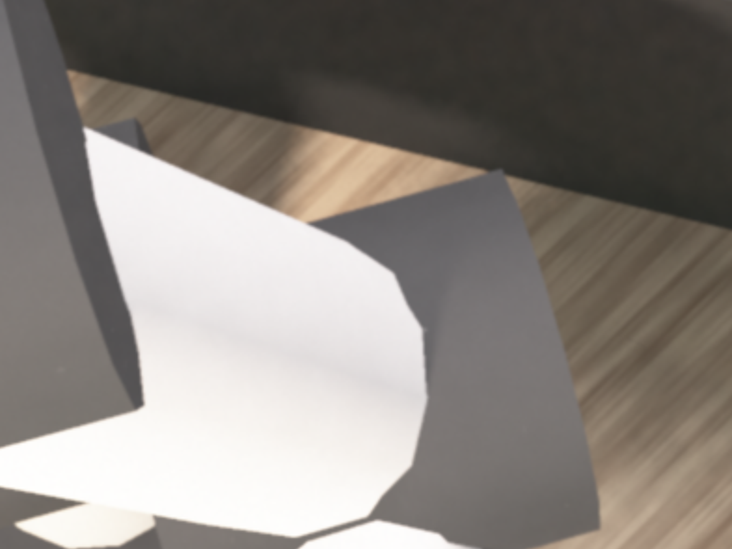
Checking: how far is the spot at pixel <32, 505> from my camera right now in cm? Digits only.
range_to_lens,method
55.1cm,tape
55.1
